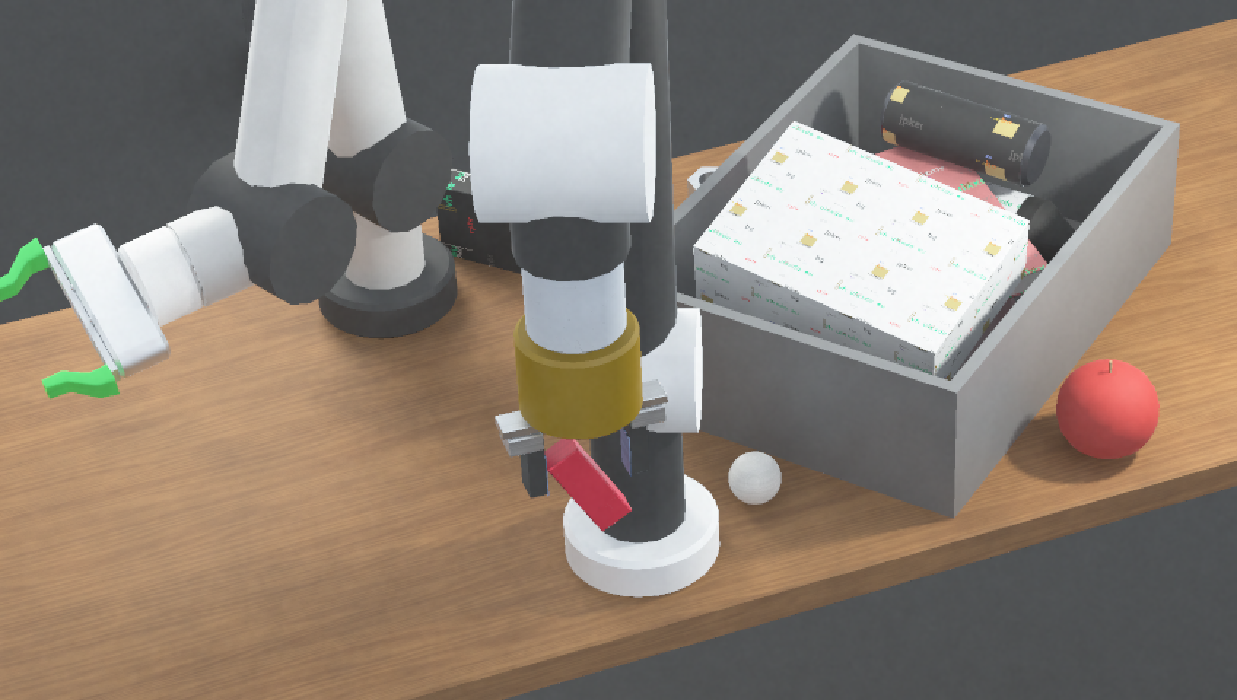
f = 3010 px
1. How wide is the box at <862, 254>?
0.22 m
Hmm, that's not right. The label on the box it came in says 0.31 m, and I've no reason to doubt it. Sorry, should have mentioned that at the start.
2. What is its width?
0.31 m
